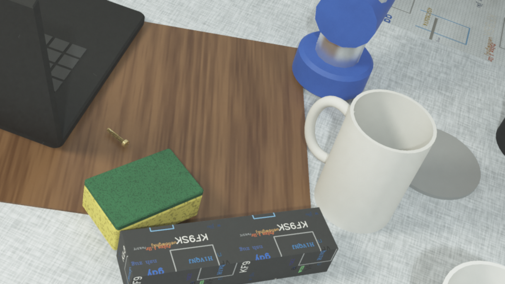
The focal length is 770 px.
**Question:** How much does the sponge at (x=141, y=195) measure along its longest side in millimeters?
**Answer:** 93 millimetres end to end.

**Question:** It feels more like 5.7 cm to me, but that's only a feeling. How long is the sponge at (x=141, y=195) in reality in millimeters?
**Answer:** About 93 millimetres, I think.

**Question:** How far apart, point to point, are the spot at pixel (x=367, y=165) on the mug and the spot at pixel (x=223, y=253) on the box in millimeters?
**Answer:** Looks like 144 millimetres.

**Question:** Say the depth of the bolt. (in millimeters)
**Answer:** I'd say 727 millimetres.

